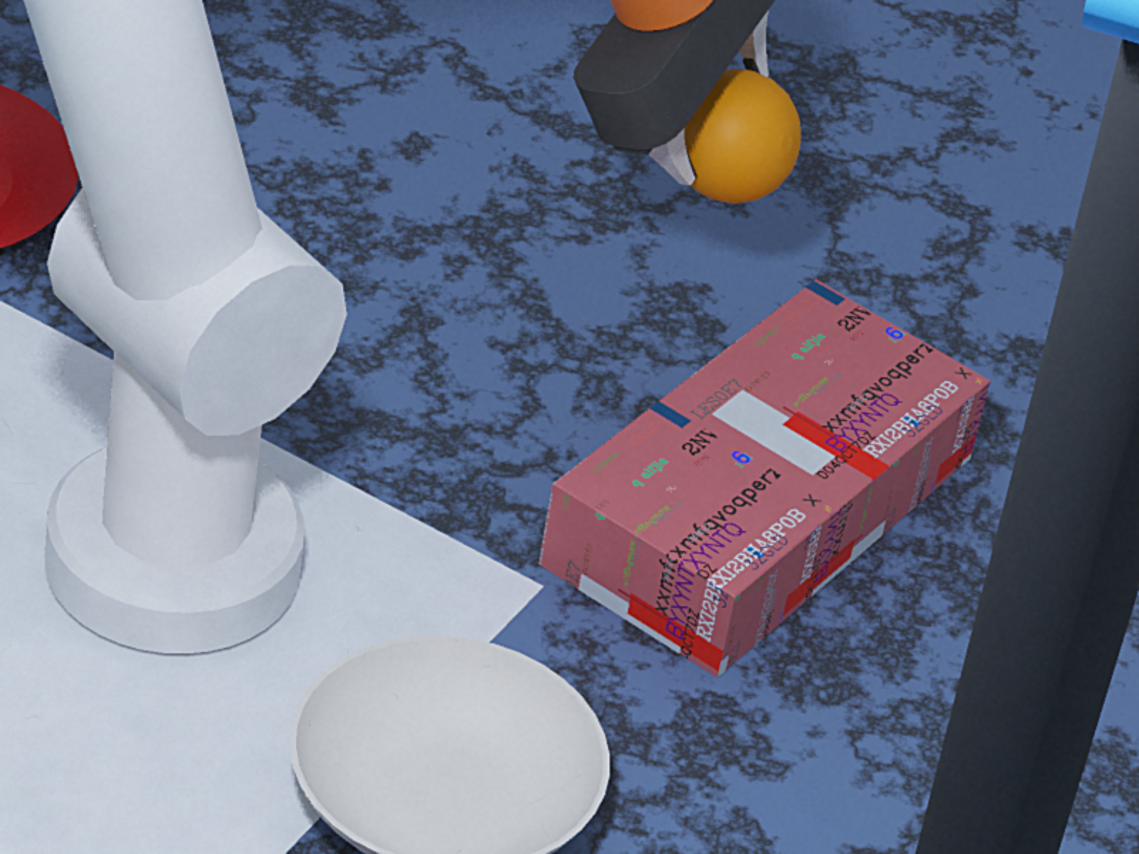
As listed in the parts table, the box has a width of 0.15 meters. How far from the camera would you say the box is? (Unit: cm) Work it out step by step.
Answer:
True size ≈ 15.0 cm (from the question)
Endpoints: (685, 380), (845, 566)
Size in the image = sqrt((845 - 685)^2 + (566 - 380)^2) = 245 px
Focal length ≈ 4070 px
Depth = focal length * true size / size in the image = 4070 * 15.0 / 245 = 249.2 cm
